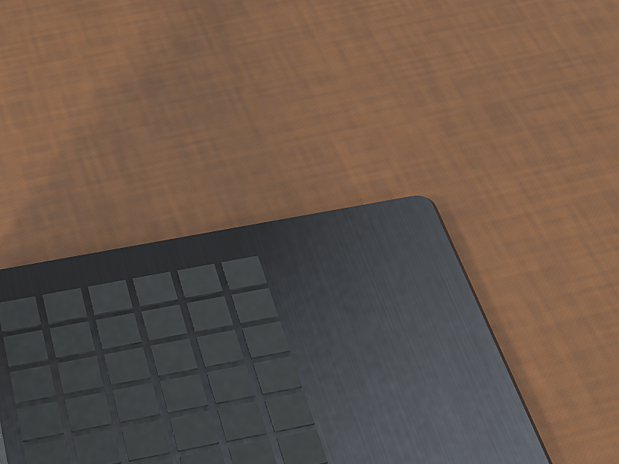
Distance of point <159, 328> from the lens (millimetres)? about 696 mm
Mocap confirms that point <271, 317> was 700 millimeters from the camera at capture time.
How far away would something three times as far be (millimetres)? 2100 mm
